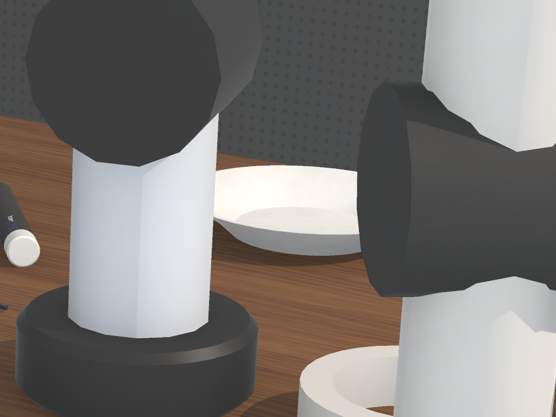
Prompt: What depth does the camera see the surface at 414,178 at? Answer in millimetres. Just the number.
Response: 626

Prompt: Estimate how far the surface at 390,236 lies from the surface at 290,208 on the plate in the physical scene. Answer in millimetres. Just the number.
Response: 499

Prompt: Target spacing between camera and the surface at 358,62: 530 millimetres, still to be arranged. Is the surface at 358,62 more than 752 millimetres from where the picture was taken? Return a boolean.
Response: True

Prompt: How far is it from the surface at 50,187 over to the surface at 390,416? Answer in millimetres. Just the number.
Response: 457

